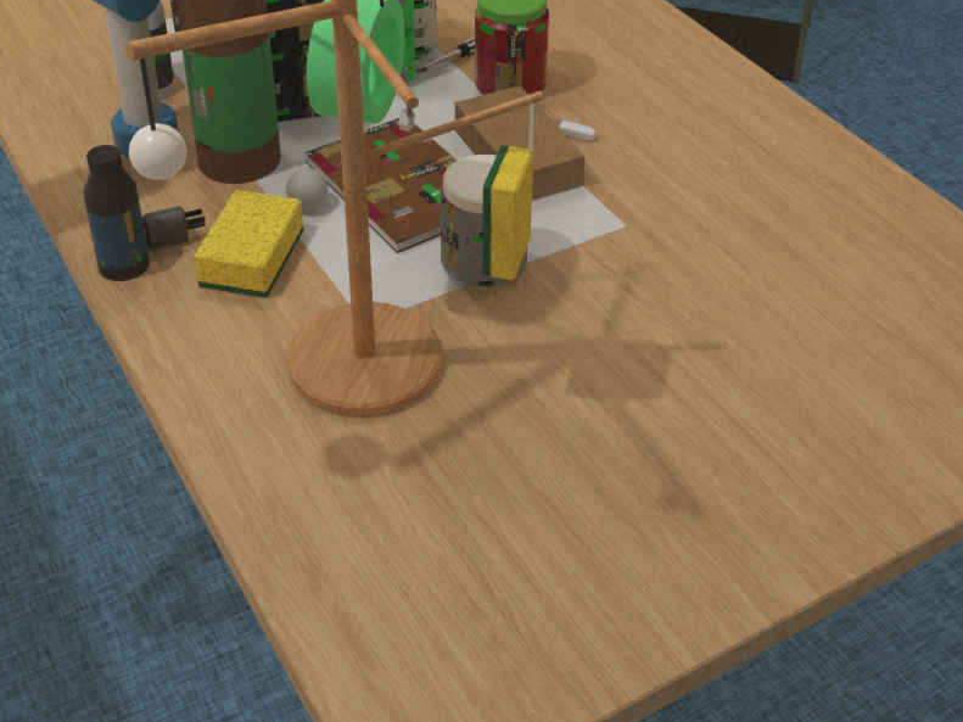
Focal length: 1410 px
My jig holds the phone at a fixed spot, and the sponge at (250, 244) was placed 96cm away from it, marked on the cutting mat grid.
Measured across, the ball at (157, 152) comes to 3cm.
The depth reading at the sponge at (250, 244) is 96cm.
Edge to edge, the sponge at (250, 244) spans 6cm.
